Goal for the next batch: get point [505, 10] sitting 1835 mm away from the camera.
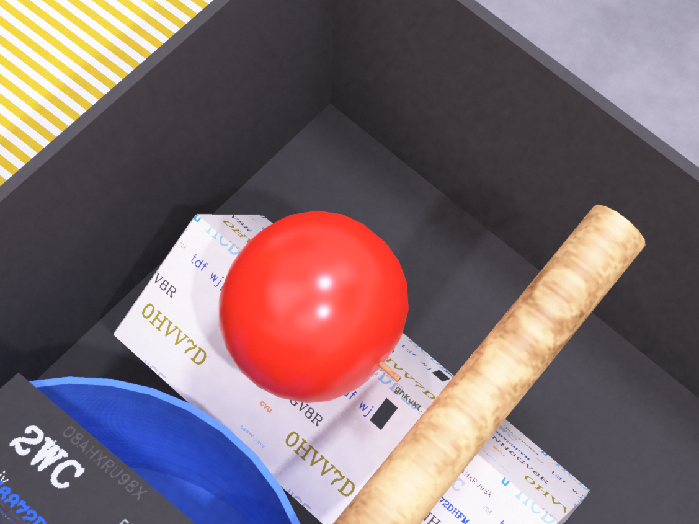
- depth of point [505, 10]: 1906 mm
